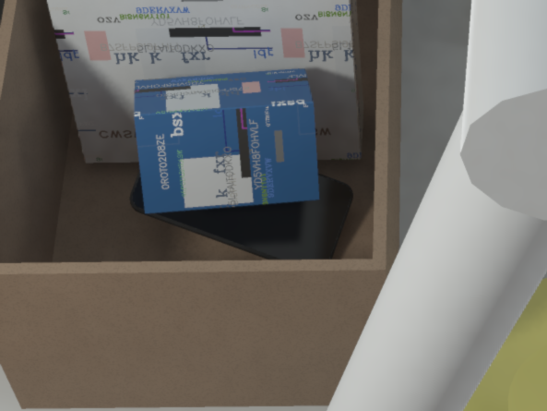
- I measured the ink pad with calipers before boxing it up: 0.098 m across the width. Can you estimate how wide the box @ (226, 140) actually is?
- Somewhere near 0.118 m.
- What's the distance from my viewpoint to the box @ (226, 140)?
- The camera is 1.147 m from the box @ (226, 140).
